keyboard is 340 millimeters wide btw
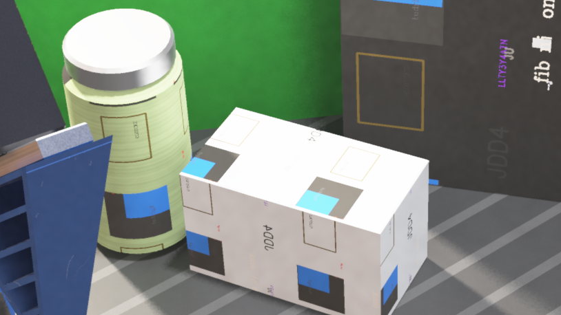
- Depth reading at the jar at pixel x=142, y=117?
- Roughly 799 millimeters
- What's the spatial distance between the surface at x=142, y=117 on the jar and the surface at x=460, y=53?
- Roughly 179 millimeters
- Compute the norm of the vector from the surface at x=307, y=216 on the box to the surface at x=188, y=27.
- Roughly 176 millimeters
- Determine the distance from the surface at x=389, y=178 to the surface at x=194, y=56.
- Roughly 178 millimeters
